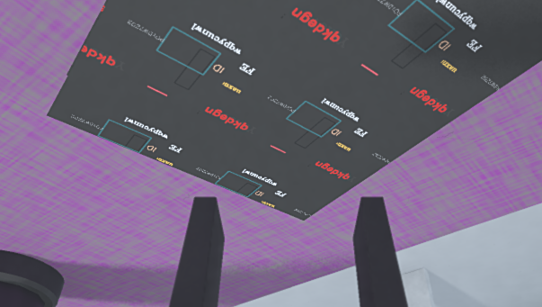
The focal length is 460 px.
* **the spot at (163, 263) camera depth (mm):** 386
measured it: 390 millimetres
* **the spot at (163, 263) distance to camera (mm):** 390
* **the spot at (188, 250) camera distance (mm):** 103
